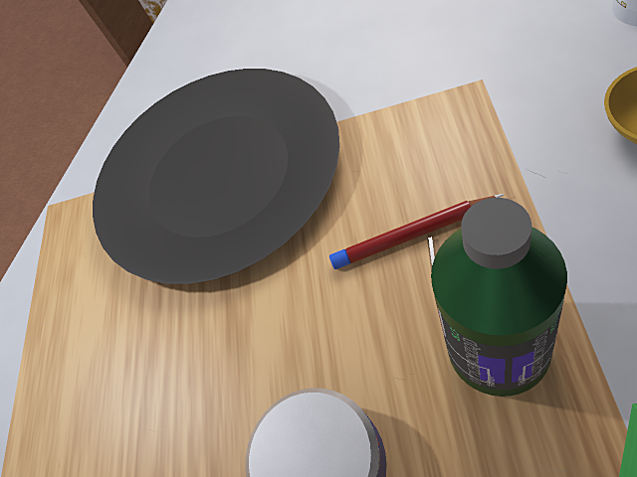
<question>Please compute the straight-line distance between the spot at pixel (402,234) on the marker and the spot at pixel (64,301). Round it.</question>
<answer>Approximately 30 cm.</answer>
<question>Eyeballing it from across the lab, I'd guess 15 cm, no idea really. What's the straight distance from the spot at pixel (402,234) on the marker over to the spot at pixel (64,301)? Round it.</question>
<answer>Approximately 30 cm.</answer>
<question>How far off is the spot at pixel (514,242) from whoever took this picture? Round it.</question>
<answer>Approximately 25 cm.</answer>
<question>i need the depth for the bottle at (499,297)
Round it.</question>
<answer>Approximately 27 cm.</answer>
